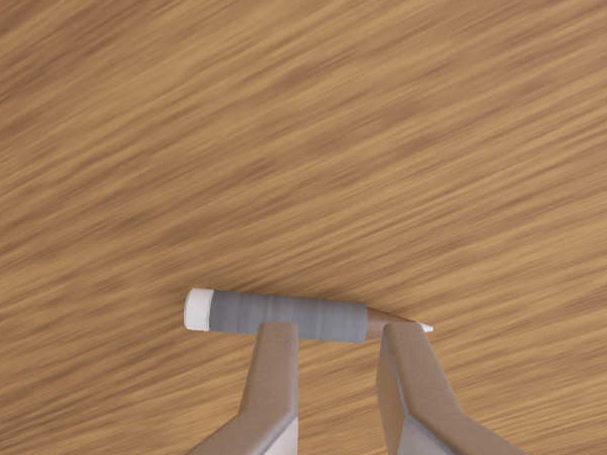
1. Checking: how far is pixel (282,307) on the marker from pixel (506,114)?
9 centimeters
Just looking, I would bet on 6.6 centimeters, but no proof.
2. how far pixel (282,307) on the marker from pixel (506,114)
9 centimeters
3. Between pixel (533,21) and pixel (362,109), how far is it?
4.9 centimeters
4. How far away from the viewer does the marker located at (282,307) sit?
13.8 centimeters
